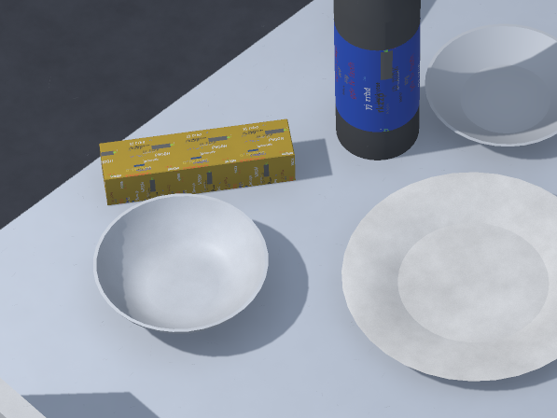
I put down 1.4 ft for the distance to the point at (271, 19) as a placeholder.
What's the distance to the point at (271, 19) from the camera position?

13.6 ft

